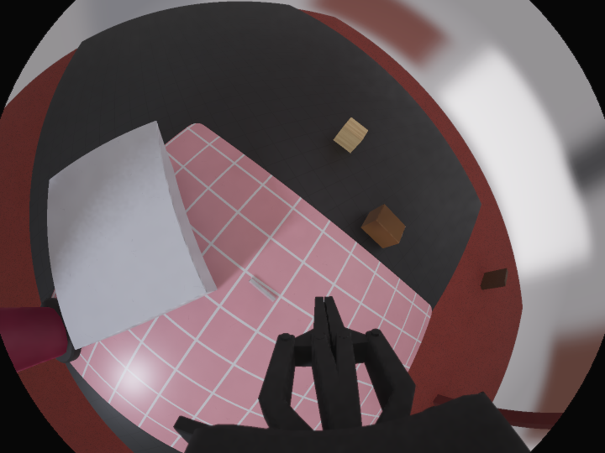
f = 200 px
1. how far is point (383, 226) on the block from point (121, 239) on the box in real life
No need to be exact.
29 cm
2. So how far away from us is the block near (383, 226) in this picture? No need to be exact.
26 cm
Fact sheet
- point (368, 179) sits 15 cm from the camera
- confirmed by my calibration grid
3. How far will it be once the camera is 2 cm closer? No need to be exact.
13 cm
